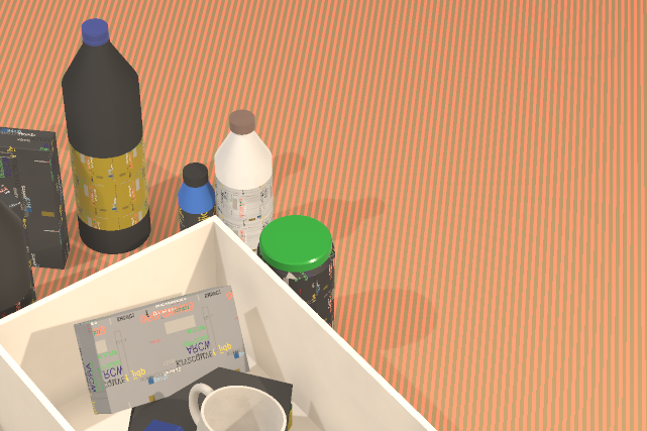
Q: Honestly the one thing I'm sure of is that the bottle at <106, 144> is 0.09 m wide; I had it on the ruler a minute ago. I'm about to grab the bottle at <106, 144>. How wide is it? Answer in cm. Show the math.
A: Actual span = 9.0 cm, as given
So the width is 9.0 cm.
